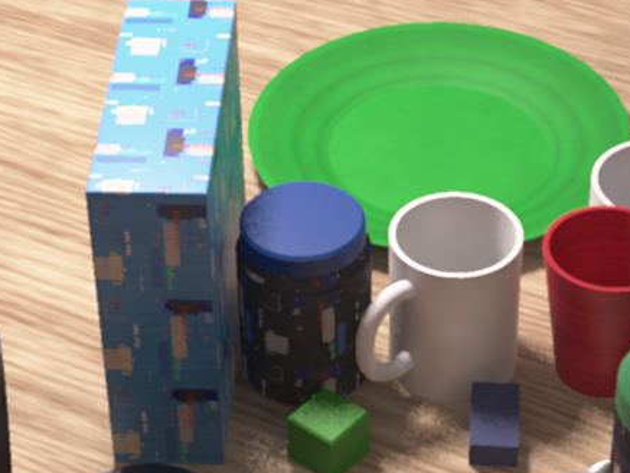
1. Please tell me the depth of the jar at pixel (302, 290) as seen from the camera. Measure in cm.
113.3
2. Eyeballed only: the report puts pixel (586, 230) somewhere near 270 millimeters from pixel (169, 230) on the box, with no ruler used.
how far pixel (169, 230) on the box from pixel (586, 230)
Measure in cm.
25.7
